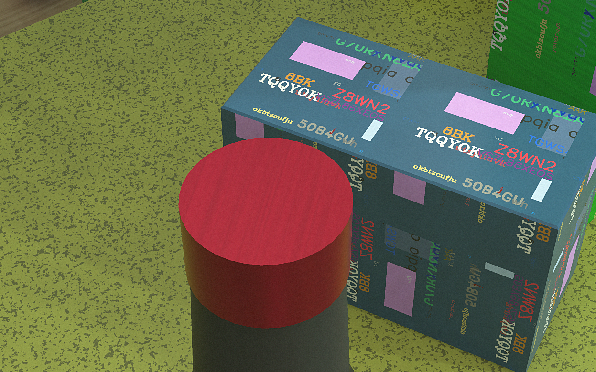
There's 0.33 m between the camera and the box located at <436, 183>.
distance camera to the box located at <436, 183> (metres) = 0.33
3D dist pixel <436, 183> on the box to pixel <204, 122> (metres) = 0.14
